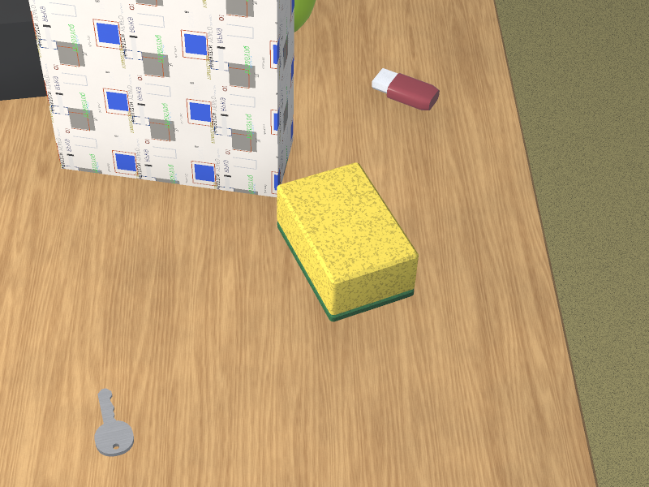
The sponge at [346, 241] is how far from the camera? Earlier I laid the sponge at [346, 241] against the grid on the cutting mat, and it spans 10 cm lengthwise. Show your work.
Actual size = 10.0 cm (given)
Edge pixels: (311, 175), (383, 305)
Size in pixels = sqrt((383 - 311)^2 + (305 - 175)^2) = 149 px
Focal length: about 1200 px
Depth = focal length * actual size / size in pixels = 1200 * 10.0 / 149 = 80.5 cm
